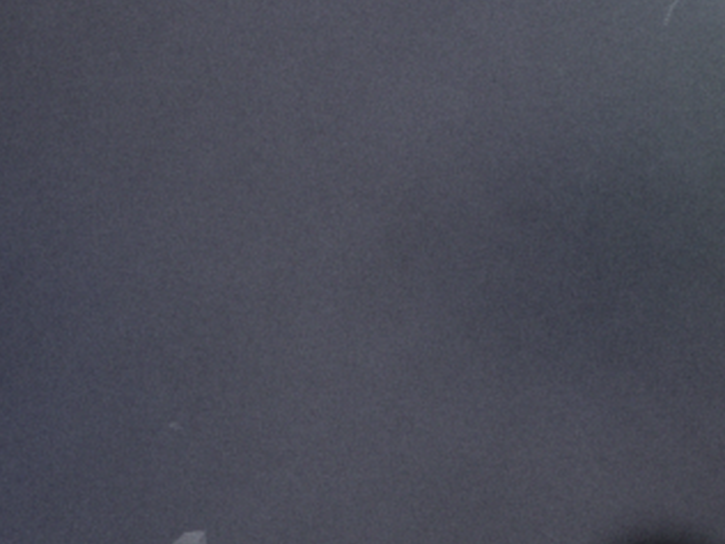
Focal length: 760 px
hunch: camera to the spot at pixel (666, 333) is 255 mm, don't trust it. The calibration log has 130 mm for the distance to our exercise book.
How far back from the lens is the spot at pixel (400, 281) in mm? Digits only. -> 233
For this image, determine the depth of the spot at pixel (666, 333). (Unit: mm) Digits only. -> 212
